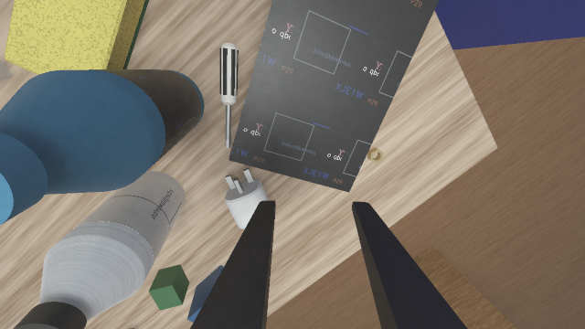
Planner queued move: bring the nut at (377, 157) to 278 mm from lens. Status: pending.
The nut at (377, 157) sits 300 mm from the camera.
